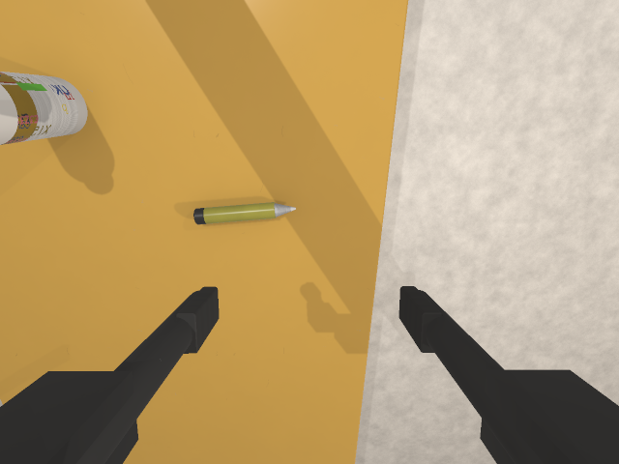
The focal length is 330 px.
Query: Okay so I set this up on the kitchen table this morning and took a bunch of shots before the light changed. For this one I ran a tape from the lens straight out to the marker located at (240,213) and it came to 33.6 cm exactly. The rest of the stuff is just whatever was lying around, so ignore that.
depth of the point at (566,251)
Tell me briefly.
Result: 113.3 cm.
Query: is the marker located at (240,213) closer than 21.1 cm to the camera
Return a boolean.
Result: false
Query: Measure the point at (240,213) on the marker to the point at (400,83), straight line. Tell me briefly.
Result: 77.6 cm
